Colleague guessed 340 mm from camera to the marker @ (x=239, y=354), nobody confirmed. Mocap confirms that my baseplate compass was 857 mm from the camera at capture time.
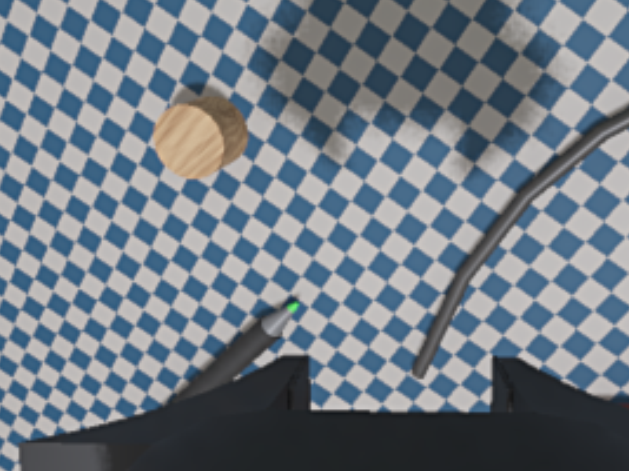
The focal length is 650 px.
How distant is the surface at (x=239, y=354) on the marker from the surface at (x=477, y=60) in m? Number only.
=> 0.16
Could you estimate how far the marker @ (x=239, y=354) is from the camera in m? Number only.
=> 0.292
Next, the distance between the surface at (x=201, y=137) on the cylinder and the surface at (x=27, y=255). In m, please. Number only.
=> 0.128
